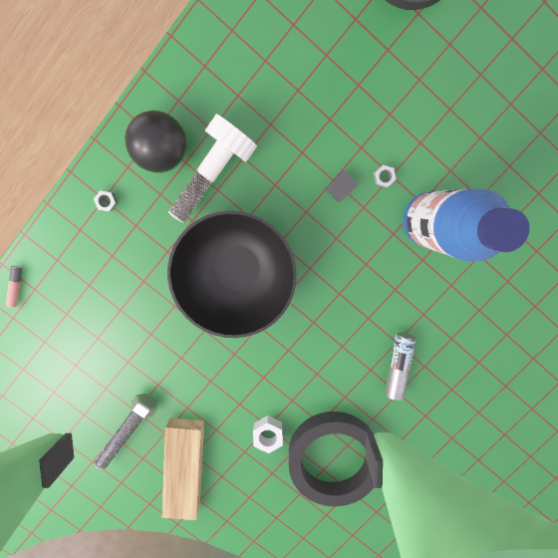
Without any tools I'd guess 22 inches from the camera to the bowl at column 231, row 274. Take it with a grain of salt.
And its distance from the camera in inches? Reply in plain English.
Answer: Relative to the camera, the bowl at column 231, row 274 sits at a depth of 18.1 inches.
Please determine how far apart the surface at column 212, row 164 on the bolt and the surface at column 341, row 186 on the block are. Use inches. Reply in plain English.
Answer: In the real scene, the surface at column 212, row 164 on the bolt and the surface at column 341, row 186 on the block are separated by 5.1 inches, point to point.
